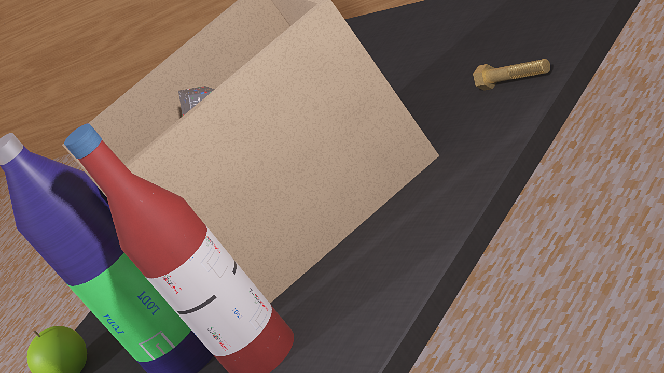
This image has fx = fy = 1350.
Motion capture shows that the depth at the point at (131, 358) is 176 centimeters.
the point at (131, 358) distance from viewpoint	176 centimeters
